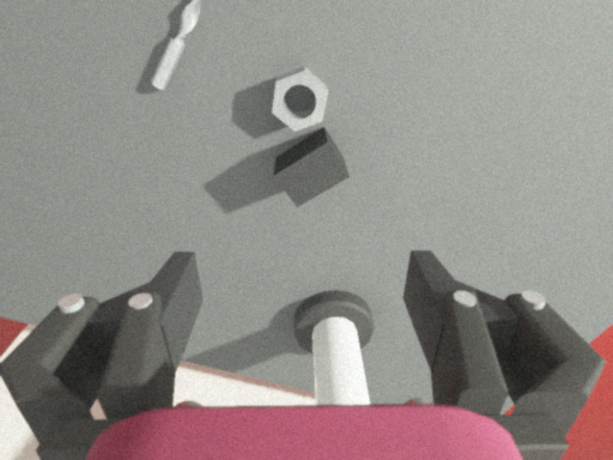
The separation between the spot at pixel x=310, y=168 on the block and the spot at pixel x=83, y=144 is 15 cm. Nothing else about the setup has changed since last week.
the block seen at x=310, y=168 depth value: 21.8 cm
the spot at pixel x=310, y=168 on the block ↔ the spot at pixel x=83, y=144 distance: 15 cm
